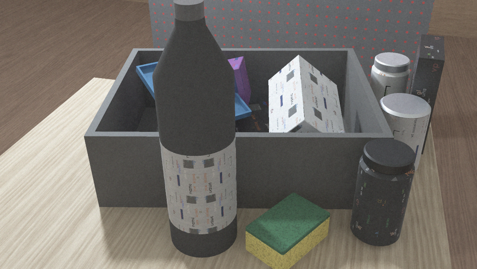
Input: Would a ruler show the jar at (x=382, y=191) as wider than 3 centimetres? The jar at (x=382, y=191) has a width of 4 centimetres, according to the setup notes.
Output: yes
